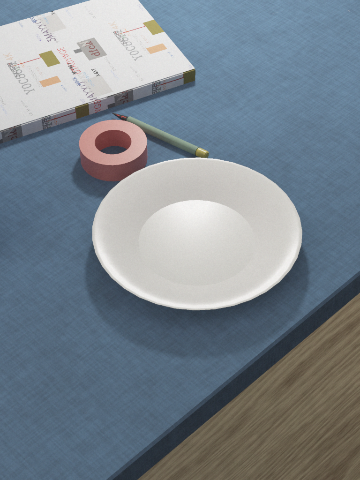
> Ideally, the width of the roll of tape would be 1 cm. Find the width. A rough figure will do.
~6 cm.
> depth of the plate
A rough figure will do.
~88 cm.
